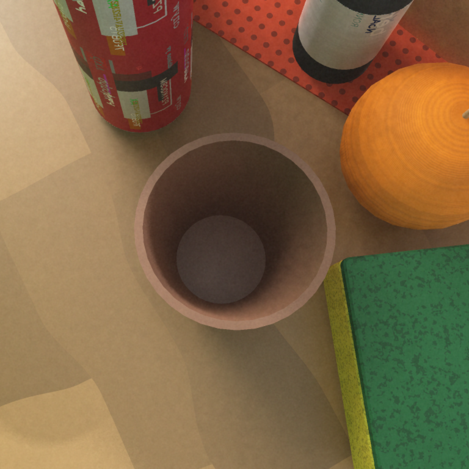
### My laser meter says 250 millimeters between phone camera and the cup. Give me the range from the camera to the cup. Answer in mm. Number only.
250

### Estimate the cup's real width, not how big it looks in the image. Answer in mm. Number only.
70

